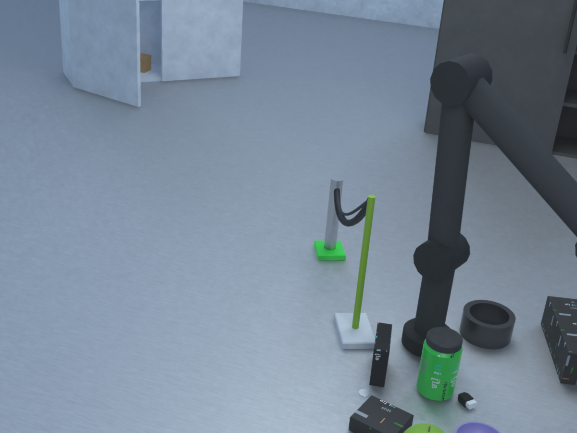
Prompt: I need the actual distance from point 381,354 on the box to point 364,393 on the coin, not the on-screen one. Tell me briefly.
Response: 7 centimeters

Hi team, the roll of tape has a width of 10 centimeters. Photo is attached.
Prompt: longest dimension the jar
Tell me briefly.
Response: It's 13 centimeters long.

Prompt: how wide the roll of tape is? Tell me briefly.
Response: 10 centimeters

